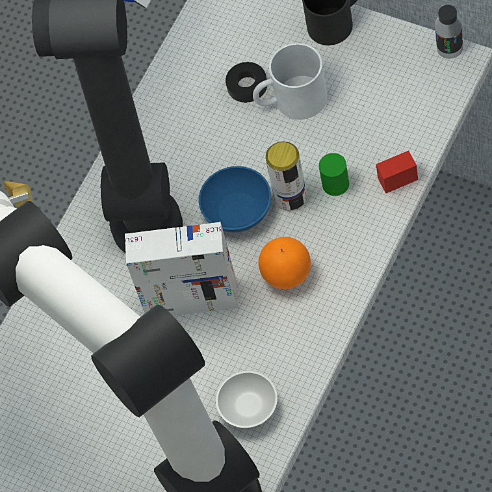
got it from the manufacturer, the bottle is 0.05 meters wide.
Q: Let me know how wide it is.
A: 0.05 meters wide.
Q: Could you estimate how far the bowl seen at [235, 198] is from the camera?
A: 4.01 meters.
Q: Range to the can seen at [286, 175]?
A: That's 3.87 meters.
